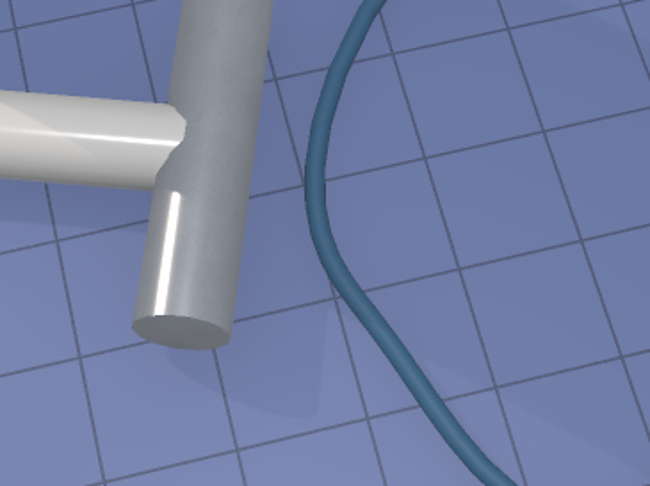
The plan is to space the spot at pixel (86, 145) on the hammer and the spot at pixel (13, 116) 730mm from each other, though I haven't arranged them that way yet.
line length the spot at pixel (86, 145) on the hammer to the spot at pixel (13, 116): 22mm
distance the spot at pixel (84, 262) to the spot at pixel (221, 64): 68mm
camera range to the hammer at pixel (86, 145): 389mm
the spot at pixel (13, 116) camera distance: 390mm
